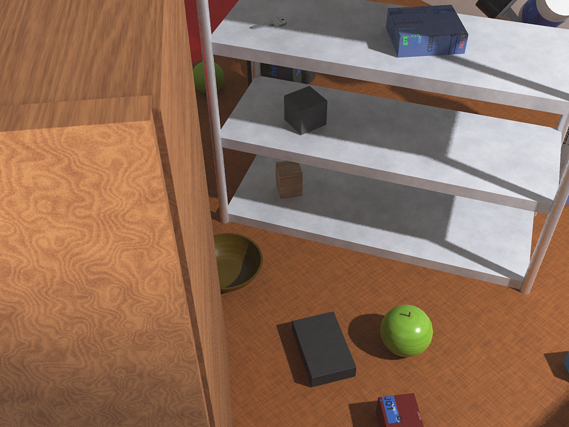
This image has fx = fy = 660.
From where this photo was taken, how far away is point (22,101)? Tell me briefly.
The distance from the camera to point (22,101) is 10.4 inches.
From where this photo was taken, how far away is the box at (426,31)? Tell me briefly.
The range from the camera to the box at (426,31) is 31 inches.
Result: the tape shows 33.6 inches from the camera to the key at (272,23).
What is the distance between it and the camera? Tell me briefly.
The camera sees the key at (272,23) at a depth of 33.6 inches.
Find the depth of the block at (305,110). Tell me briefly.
The distance from the camera to the block at (305,110) is 35.8 inches.
